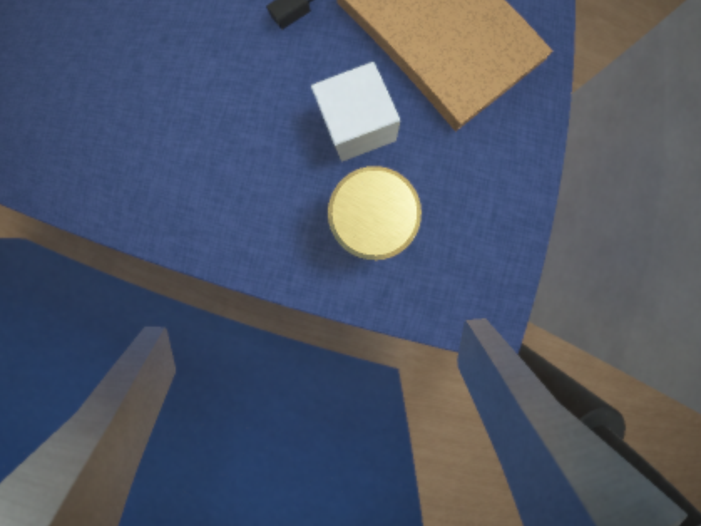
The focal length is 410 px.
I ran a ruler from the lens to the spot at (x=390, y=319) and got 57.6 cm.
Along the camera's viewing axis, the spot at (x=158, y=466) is 67.4 cm out.
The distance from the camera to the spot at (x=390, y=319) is 57.6 cm.
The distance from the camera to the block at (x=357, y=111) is 46 cm.
